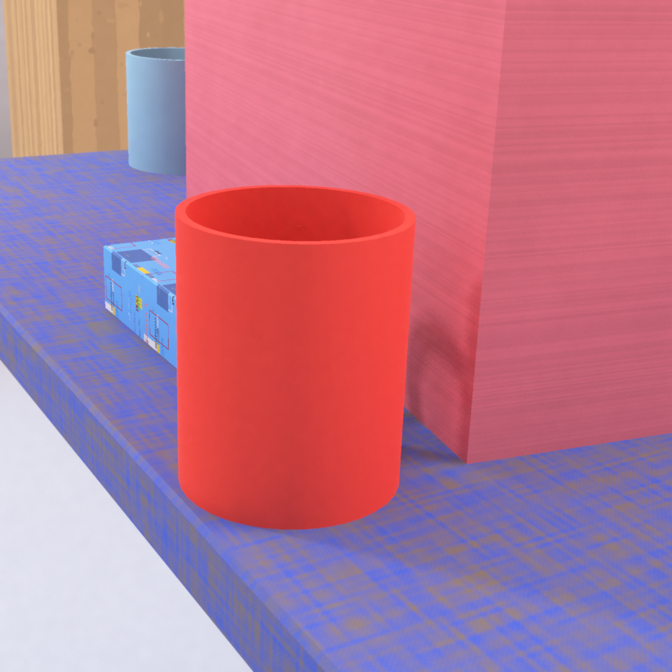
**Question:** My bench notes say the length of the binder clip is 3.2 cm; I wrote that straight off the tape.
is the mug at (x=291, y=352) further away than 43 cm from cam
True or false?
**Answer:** False.

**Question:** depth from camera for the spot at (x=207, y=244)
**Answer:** 31.8 cm.

